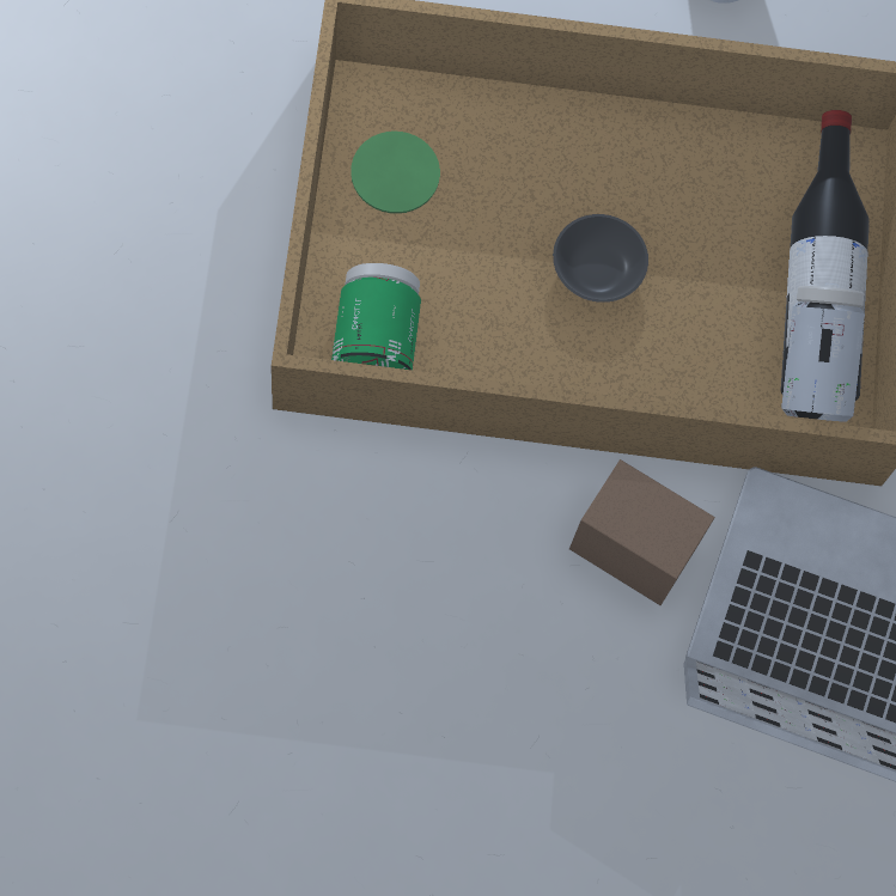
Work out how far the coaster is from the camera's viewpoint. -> The coaster sits about 2.28 meters away.
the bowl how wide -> roughly 0.09 meters
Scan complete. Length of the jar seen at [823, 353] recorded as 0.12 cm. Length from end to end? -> I think there's been a mix-up: it looks like 0.12 meters, not 0.12 cm.
